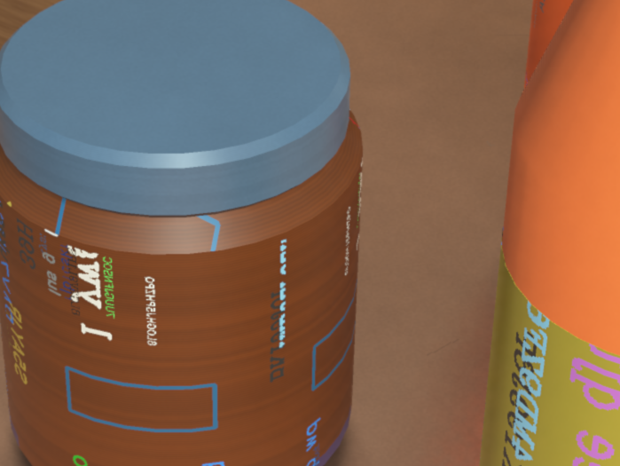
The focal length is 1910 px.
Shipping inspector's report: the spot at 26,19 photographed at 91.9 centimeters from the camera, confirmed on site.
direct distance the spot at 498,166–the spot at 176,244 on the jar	14.7 centimeters
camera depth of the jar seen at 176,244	29.5 centimeters
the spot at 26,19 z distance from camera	91.9 centimeters
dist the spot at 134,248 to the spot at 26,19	64.2 centimeters
